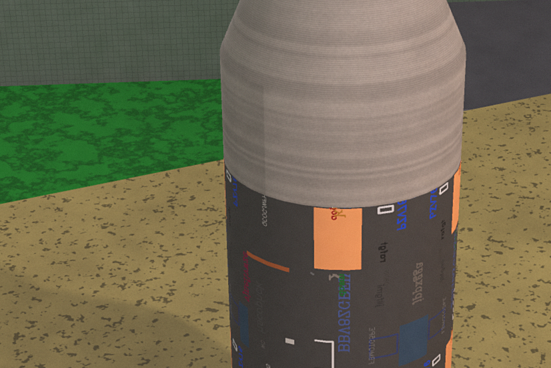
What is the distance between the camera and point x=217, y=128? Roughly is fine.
2.87 m.
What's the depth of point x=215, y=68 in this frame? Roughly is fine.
3.1 m.
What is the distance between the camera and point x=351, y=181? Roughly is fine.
0.42 m.
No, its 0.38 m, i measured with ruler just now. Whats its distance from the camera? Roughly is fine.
0.38 m.
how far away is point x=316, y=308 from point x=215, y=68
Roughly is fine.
2.46 m.
